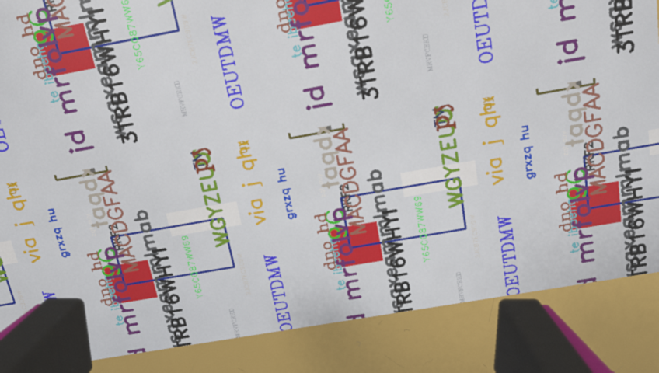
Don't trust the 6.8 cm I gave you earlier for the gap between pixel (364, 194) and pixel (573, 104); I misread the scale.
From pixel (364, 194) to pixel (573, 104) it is 8.1 cm.
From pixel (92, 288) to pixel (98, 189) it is 4 cm.
